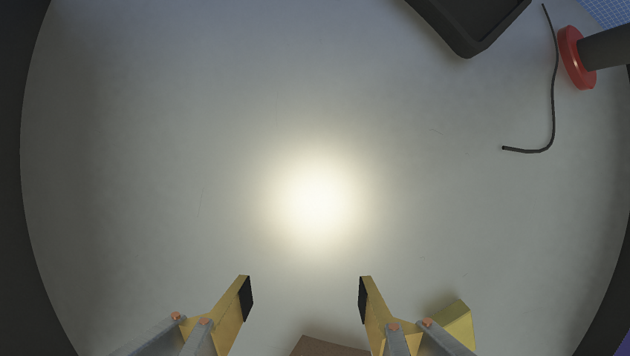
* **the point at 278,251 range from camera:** 17 centimeters
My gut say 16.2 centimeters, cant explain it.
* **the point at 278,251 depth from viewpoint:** 17 centimeters
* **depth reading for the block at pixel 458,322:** 15.3 centimeters
